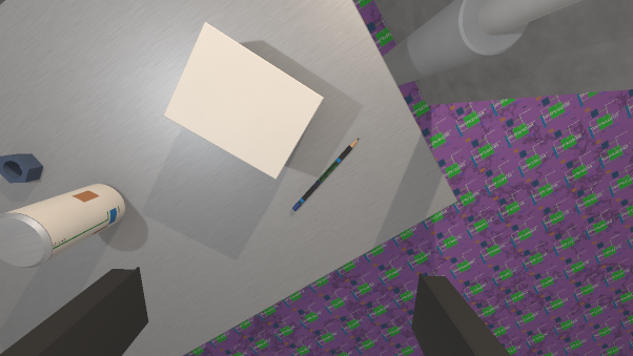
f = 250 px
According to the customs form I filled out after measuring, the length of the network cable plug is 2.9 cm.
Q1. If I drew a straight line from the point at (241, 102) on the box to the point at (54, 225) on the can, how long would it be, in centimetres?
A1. 24.9 cm

